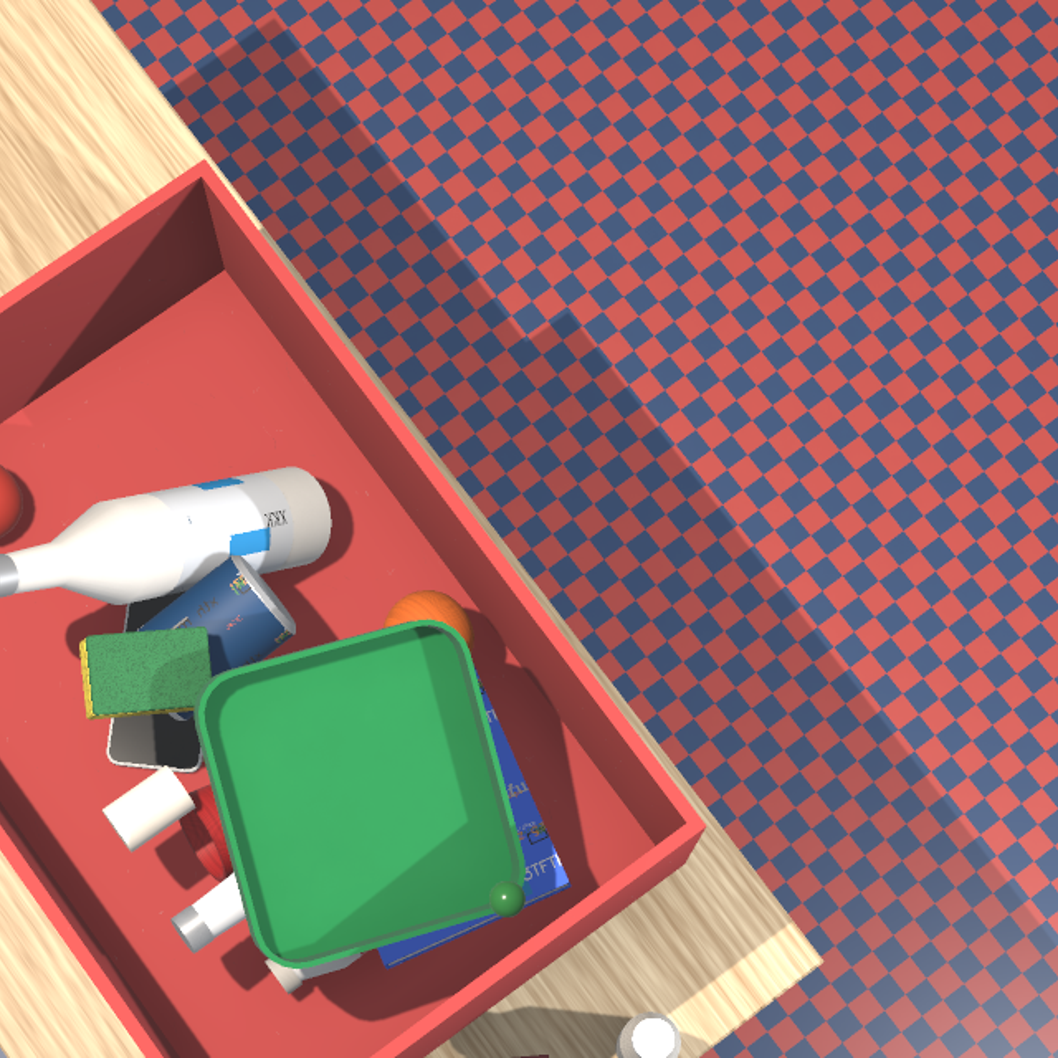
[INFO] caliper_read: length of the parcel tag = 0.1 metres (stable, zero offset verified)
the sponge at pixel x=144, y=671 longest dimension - 0.09 metres.
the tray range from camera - 2.16 metres.
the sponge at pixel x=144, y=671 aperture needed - 0.06 metres.
